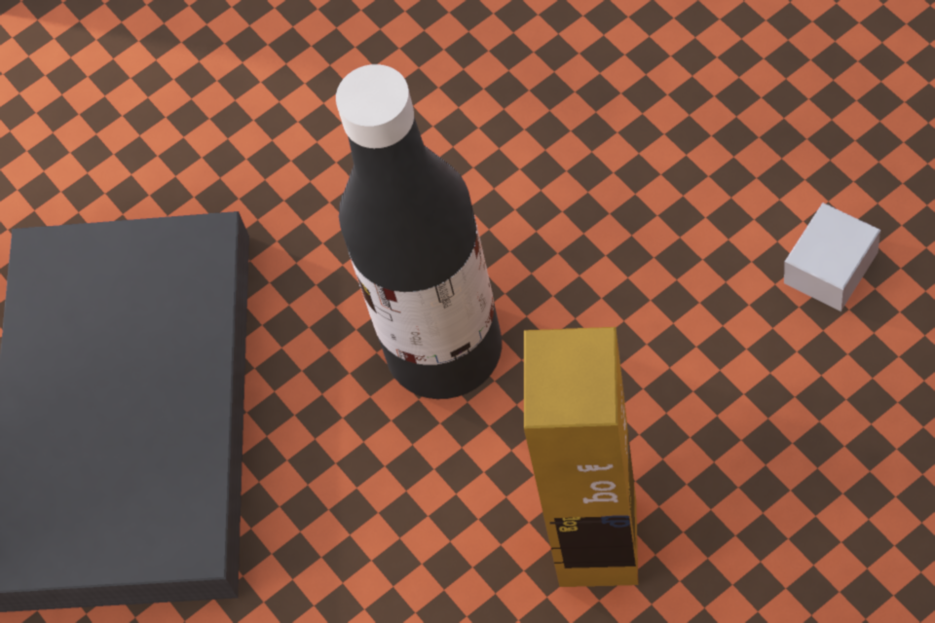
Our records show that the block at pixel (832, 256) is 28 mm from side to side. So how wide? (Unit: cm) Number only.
2.8
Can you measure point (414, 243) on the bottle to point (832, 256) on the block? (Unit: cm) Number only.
18.4
